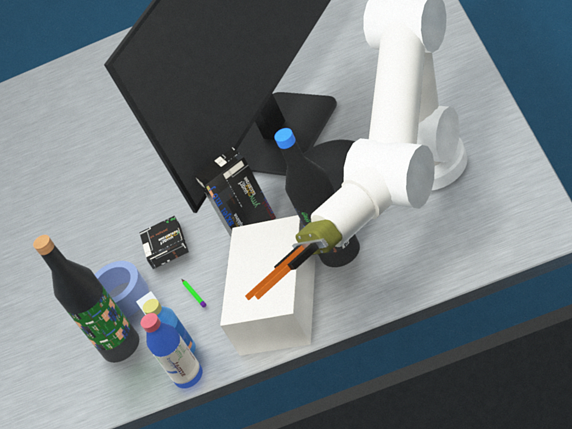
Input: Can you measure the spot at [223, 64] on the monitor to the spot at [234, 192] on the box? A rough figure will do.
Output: 24 centimeters
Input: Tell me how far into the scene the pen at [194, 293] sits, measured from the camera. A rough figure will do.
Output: 207 centimeters
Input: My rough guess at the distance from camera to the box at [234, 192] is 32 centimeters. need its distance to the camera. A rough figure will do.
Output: 205 centimeters
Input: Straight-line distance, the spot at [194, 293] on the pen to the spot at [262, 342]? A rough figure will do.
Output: 22 centimeters
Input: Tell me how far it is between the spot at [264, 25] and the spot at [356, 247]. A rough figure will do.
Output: 49 centimeters
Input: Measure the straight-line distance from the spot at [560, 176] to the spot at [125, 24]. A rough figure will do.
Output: 191 centimeters
